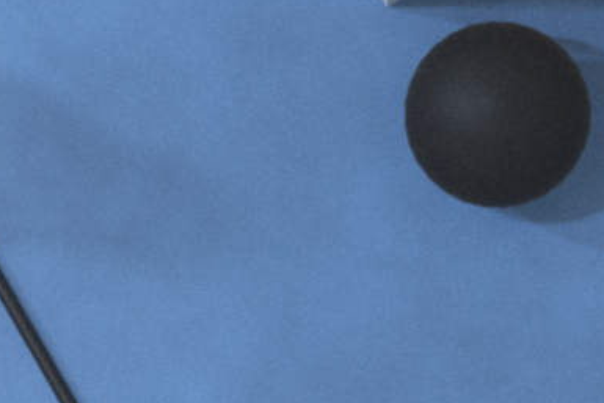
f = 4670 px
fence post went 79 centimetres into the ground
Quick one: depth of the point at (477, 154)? about 139 centimetres
